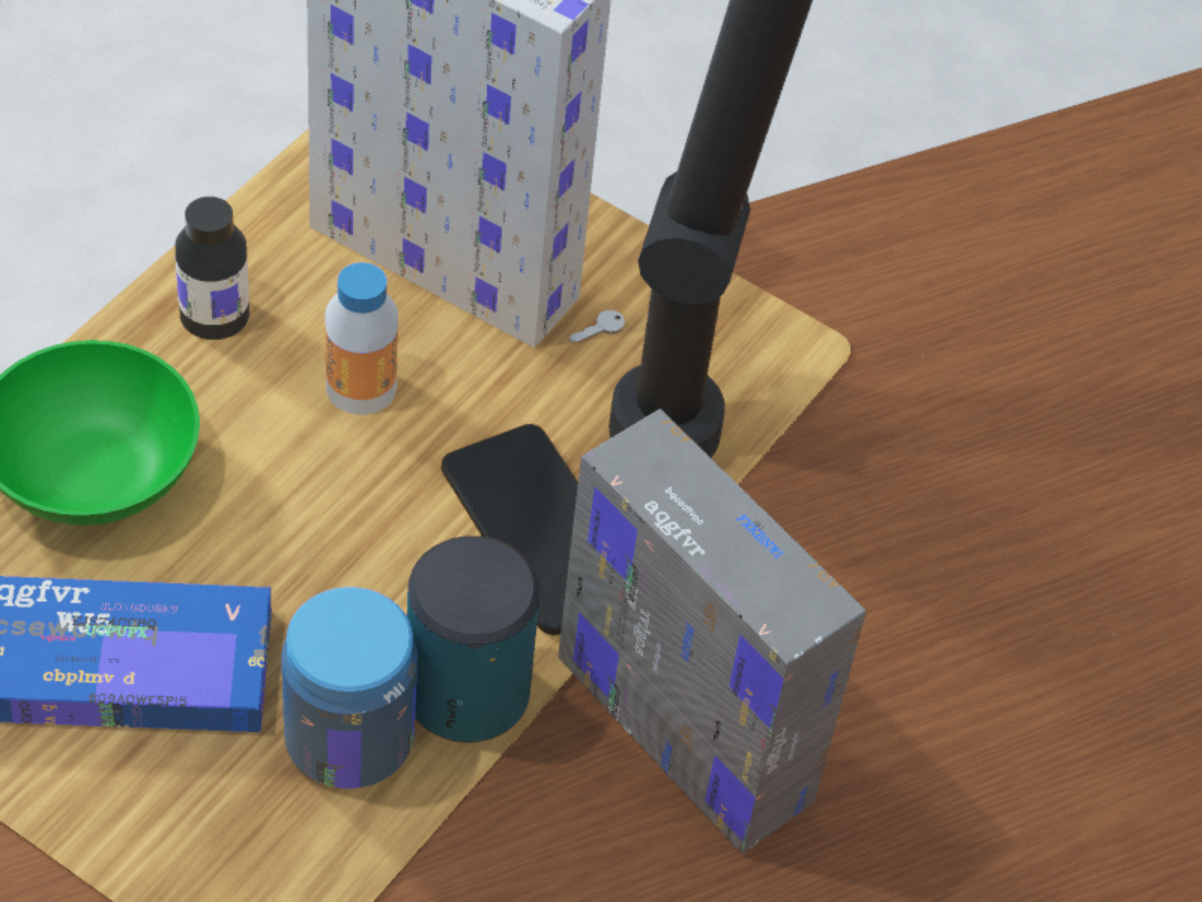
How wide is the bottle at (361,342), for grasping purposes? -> 4 cm
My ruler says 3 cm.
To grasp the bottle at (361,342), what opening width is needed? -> 3 cm
